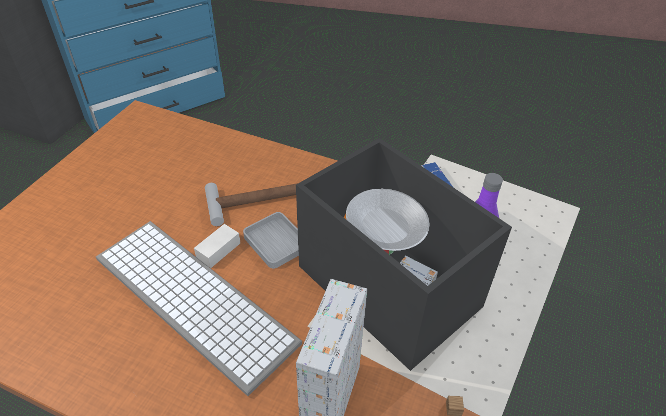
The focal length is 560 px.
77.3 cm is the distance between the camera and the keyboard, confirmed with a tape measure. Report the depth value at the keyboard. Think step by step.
Depth = 77.3 cm, as given
No estimate is needed, so the answer is 77.3 cm.
